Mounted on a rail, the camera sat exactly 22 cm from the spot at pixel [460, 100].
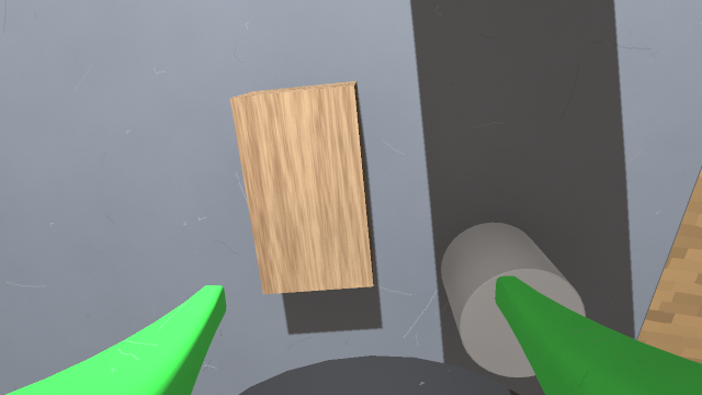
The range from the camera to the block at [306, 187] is 19.7 cm.
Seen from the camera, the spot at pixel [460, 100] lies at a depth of 22 cm.
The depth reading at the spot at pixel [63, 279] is 25.6 cm.
